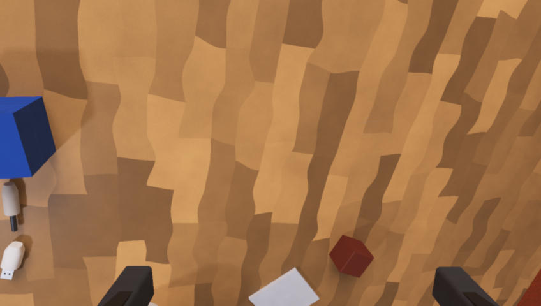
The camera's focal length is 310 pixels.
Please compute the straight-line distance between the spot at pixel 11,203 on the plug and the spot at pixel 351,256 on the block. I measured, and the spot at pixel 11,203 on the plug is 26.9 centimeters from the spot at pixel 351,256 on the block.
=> 26.9 centimeters.
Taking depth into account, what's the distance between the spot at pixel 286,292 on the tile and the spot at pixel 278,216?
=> Roughly 9.3 centimeters.
